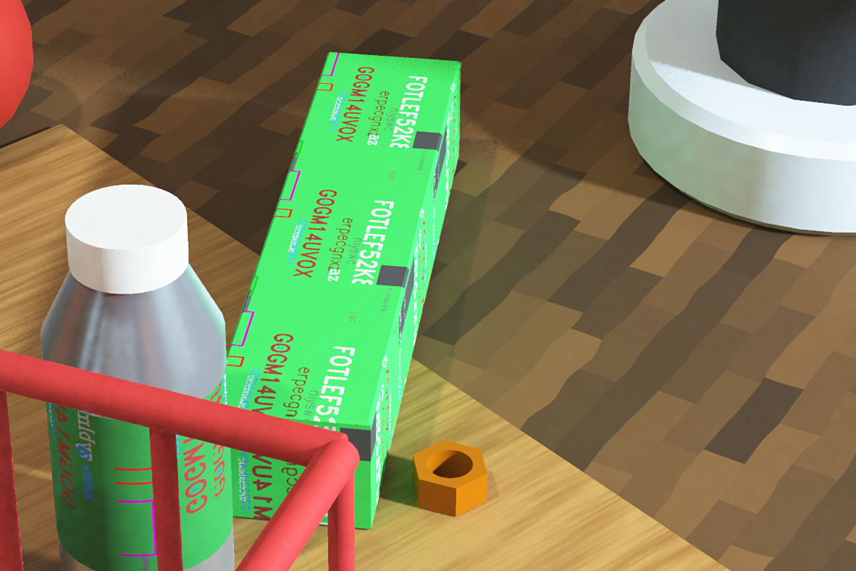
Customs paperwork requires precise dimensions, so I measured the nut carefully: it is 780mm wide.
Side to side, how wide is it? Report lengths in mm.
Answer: That 780mm doesn't fit this picture. I'd estimate 20mm.
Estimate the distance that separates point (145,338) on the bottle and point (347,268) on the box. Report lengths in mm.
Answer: About 128mm
